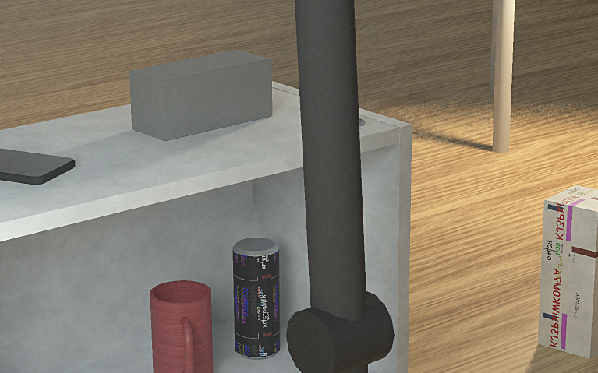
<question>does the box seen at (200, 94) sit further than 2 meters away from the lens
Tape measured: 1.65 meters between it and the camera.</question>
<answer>no</answer>
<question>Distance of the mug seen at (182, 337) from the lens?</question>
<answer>1.72 meters from the camera.</answer>
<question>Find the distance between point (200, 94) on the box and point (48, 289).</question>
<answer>Straight line: 0.3 meters.</answer>
